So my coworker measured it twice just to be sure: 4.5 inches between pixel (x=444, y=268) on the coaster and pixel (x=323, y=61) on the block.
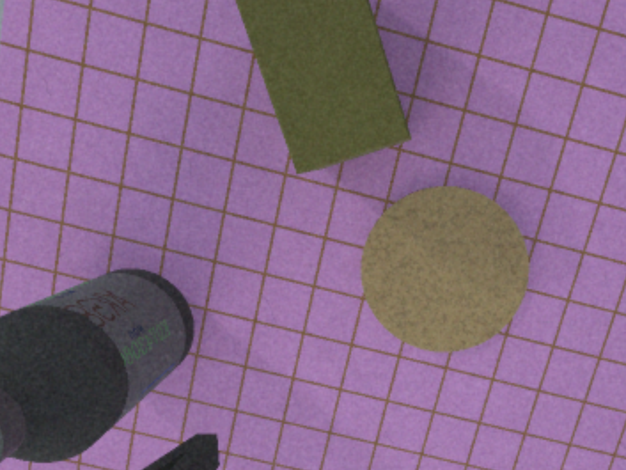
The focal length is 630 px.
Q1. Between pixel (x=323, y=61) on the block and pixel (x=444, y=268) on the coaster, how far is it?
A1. 4.5 inches

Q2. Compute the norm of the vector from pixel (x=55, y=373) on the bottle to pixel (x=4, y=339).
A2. approx. 0.8 inches

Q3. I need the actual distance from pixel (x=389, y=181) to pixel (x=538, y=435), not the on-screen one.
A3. approx. 5.8 inches

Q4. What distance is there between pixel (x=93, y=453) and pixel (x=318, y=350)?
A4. approx. 5.1 inches

